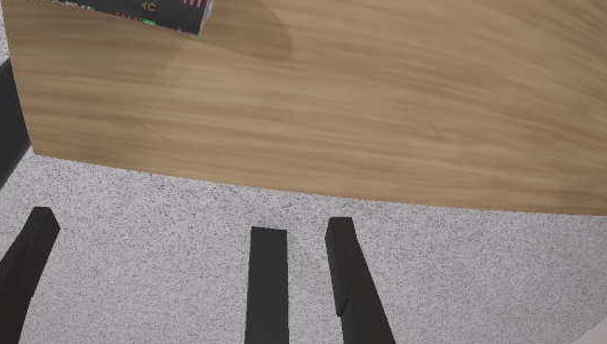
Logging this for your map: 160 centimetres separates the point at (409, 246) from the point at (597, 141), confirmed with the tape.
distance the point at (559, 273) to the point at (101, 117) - 292 centimetres
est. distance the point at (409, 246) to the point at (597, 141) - 160 centimetres
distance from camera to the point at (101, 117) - 14 centimetres
